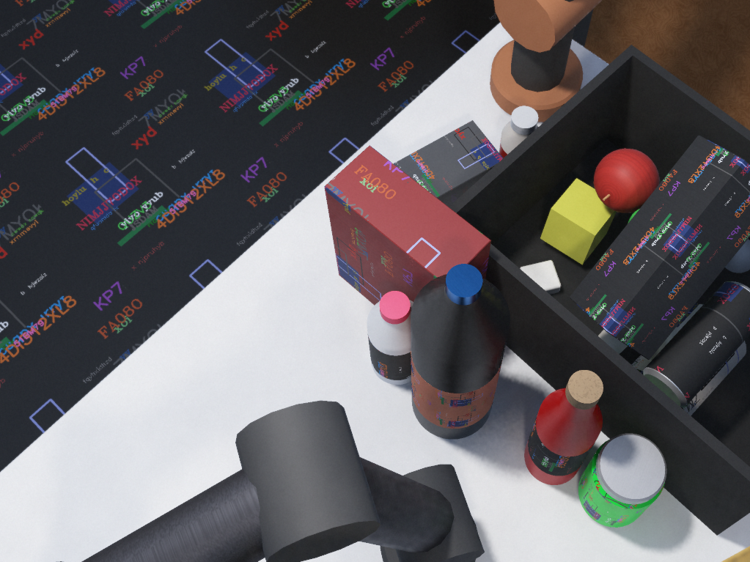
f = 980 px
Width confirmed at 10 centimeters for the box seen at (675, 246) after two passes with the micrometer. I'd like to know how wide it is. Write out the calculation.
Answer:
Physical size ≈ 10.0 cm, as given
No estimate is needed, so the answer is 10.0 cm.
